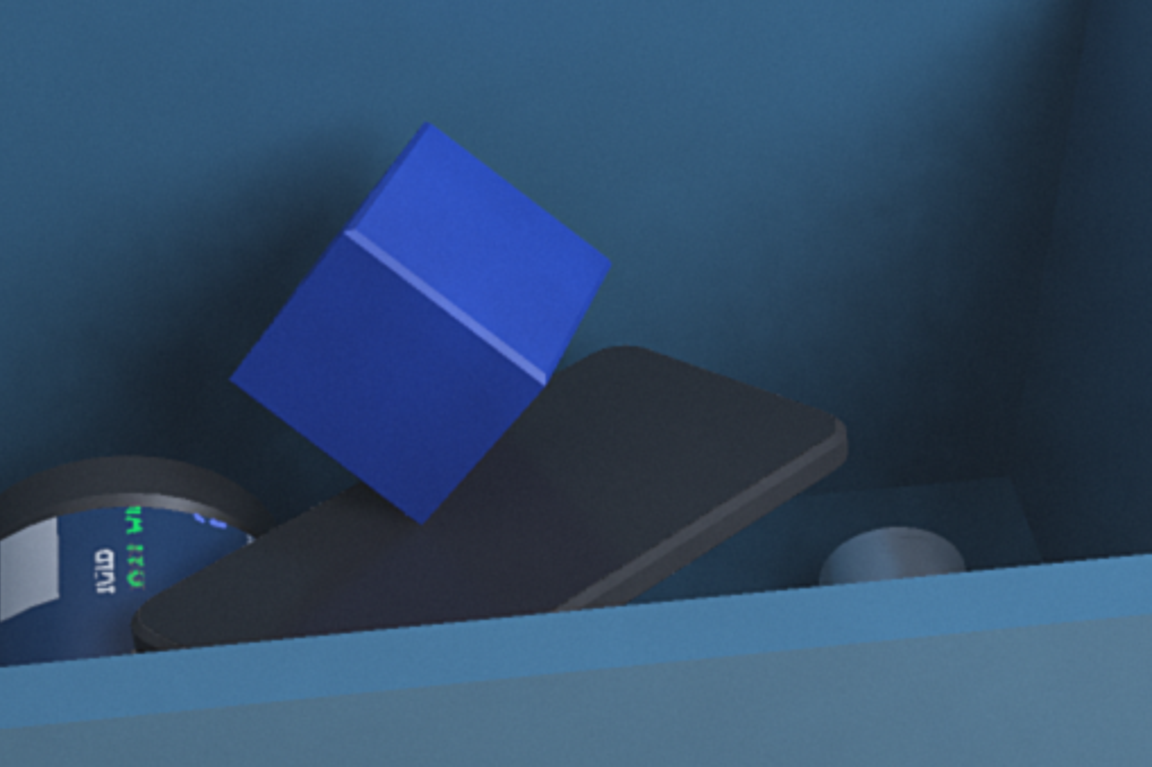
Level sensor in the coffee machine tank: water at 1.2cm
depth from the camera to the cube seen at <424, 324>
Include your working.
True size: about 4.8 cm
Opposite edges: (327, 250), (529, 403)
Size in pixels = sqrt((529 - 327)^2 + (403 - 250)^2) = 253 px
Focal length: about 2720 px
Depth = focal length * true size / size in pixels = 2720 * 4.8 / 253 = 51.6 cm
